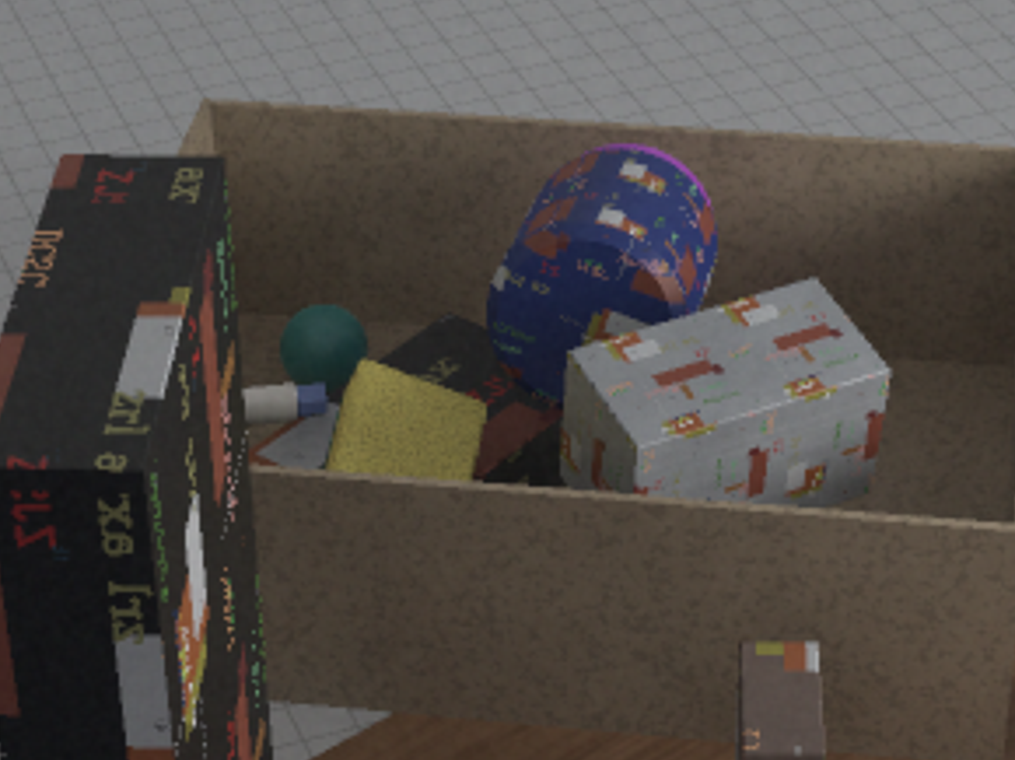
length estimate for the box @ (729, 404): 0.13m
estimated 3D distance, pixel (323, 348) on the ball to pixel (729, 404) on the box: 0.29m
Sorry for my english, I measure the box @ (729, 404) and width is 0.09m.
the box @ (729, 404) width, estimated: 0.09m
